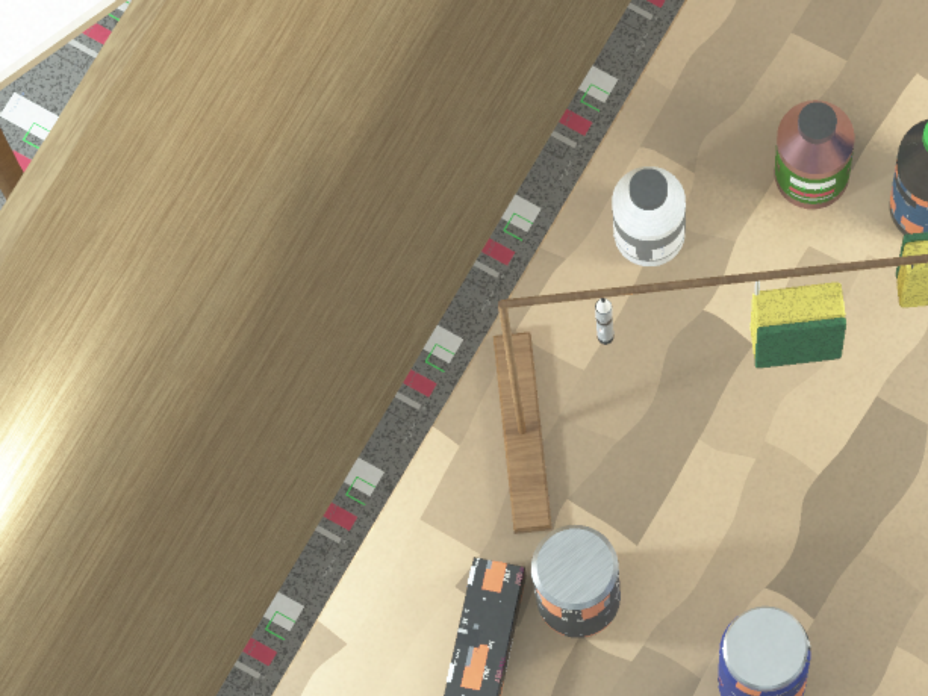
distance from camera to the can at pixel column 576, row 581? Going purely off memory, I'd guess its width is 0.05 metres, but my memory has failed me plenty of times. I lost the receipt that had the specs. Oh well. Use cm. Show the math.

Actual size: about 6.4 cm
Endpoints: (534, 584), (618, 578)
Size in the image = sqrt((618 - 534)^2 + (584 - 578)^2) = 84 px
Focal length: about 4170 px
Depth = focal length * actual size / size in the image = 4170 * 6.4 / 84 = 317.7 cm
